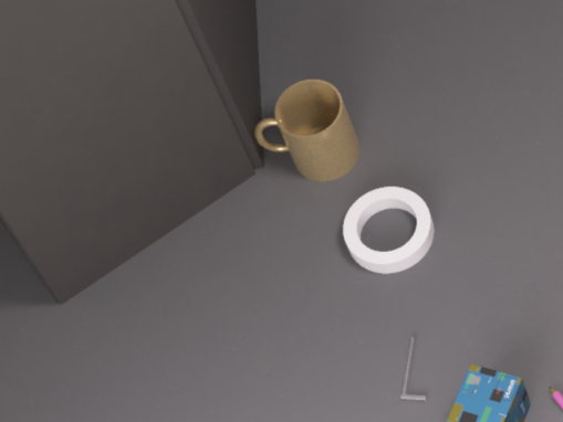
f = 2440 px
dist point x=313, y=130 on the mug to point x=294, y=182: 0.08 metres
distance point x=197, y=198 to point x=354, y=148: 0.21 metres
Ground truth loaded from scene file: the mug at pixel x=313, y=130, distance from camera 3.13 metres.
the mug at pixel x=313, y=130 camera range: 3.13 metres
